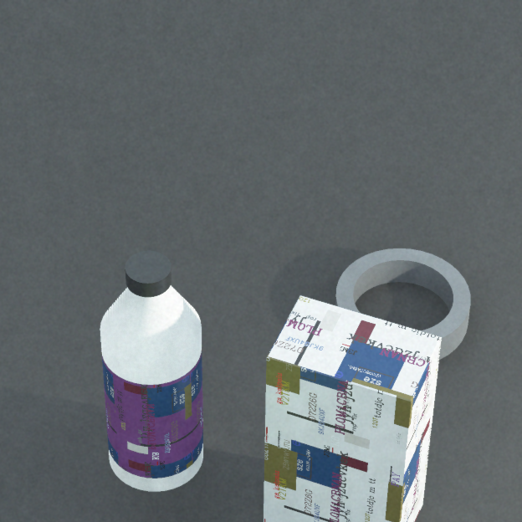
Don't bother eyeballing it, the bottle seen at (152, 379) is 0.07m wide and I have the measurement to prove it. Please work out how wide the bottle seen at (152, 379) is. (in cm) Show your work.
Actual size = 7.0 cm (from the question)
Answer: 7.0 cm
